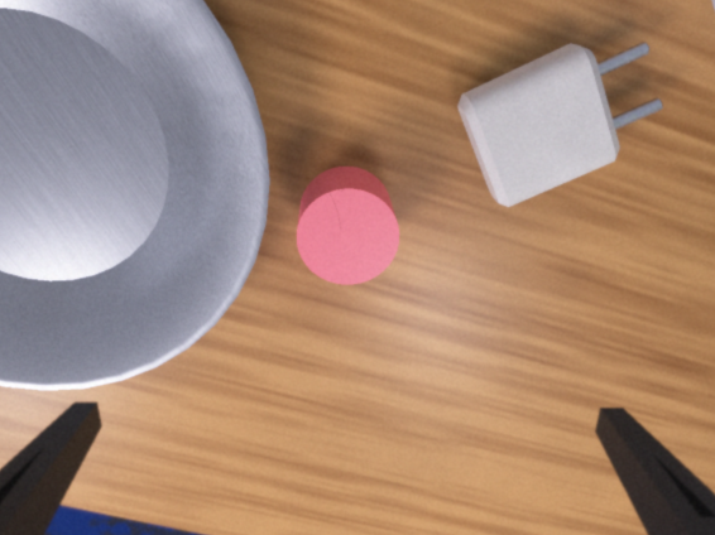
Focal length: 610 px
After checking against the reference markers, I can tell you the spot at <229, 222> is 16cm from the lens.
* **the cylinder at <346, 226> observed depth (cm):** 15.3
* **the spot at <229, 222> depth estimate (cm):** 16
